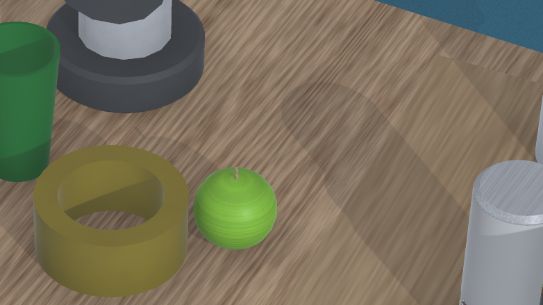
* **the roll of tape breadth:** 0.11 meters.
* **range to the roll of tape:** 1.85 meters.
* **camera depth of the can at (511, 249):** 1.78 meters.
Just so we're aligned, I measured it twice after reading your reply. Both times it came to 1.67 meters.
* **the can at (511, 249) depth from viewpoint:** 1.67 meters.
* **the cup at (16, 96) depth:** 1.79 meters.
